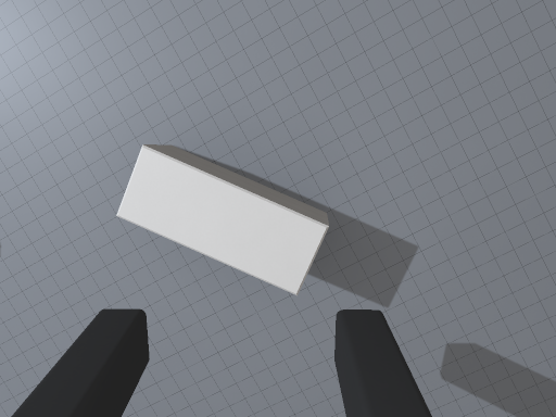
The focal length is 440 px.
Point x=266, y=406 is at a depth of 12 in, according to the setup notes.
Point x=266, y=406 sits 12 in from the camera.
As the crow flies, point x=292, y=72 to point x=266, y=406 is 9 in.
